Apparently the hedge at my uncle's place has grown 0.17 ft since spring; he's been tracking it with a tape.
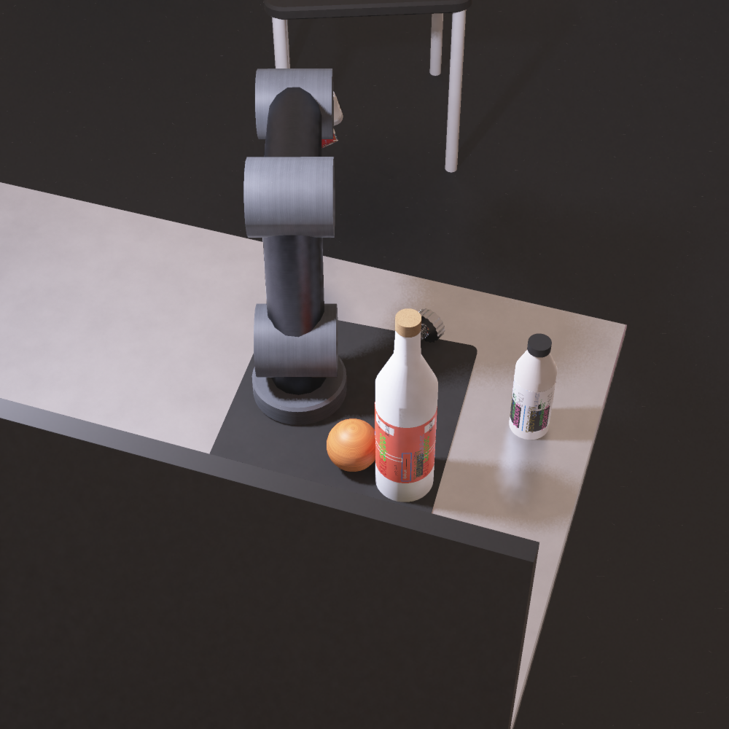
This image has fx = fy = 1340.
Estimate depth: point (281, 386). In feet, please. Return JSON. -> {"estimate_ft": 5.9}
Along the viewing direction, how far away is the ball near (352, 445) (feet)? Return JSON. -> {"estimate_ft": 5.6}
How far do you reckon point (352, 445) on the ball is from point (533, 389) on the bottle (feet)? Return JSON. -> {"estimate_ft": 0.8}
